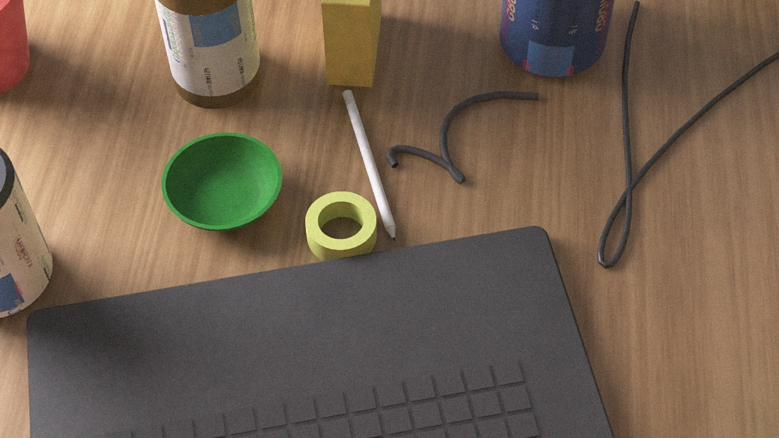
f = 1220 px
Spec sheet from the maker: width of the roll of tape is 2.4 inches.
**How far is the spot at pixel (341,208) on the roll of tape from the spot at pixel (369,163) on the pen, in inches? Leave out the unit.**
2.3

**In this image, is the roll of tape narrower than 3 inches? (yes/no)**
yes

